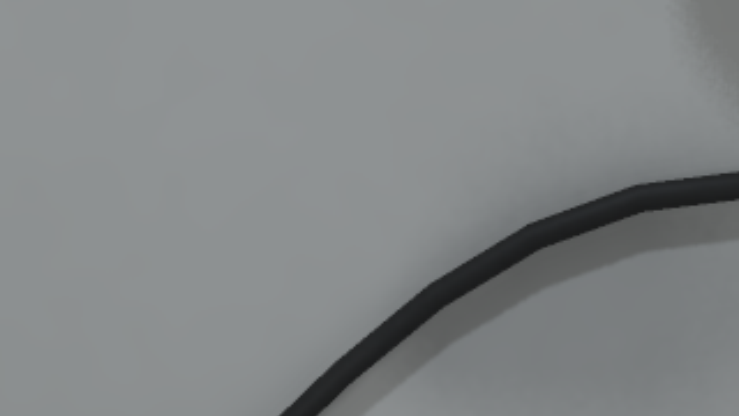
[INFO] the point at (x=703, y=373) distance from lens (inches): 7.5
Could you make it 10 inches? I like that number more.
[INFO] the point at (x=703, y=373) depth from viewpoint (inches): 7.5
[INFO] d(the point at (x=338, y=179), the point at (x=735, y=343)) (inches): 2.7
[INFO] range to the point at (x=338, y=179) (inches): 7.3
